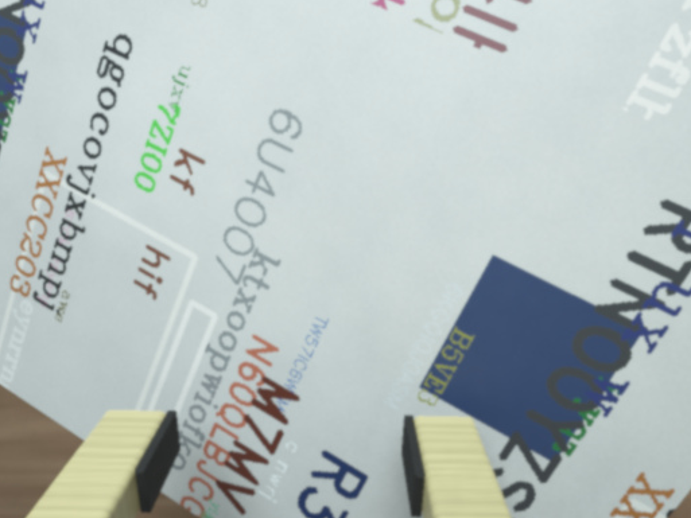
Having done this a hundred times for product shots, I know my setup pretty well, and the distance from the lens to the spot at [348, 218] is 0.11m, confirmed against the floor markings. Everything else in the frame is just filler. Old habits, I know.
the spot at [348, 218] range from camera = 0.11m
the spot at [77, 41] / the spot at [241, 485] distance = 0.12m
